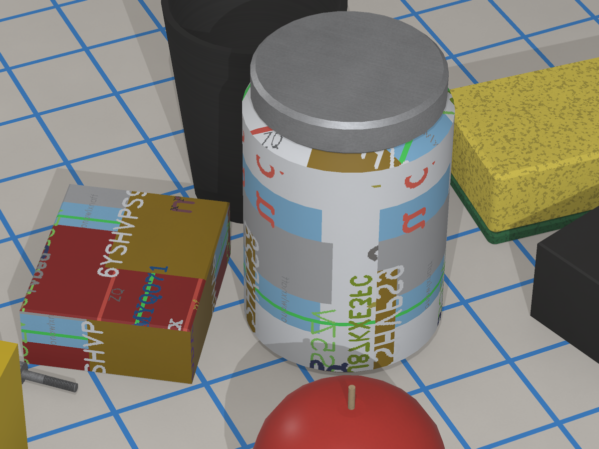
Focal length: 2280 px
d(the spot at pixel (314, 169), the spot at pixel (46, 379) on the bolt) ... 5.9 inches
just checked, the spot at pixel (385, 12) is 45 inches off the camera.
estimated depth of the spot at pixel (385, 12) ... 45 inches
